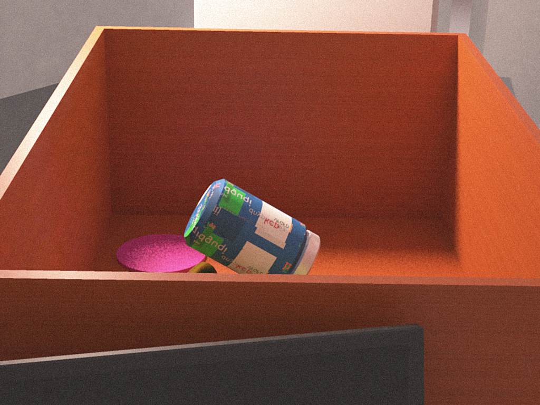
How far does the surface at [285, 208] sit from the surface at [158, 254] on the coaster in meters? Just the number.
0.176
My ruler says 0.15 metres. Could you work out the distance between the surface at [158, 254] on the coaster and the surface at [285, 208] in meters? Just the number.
0.15
